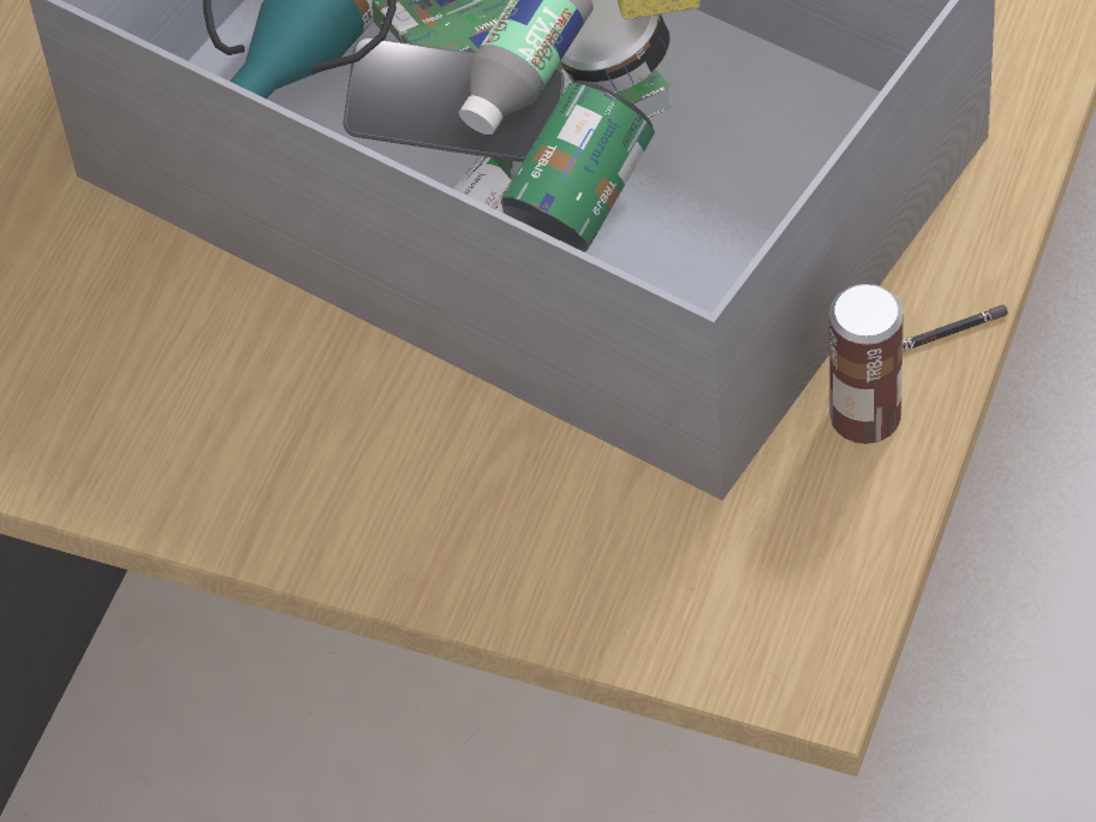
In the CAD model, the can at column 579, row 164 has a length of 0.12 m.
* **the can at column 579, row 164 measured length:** 0.12 m
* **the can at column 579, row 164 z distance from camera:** 2.69 m
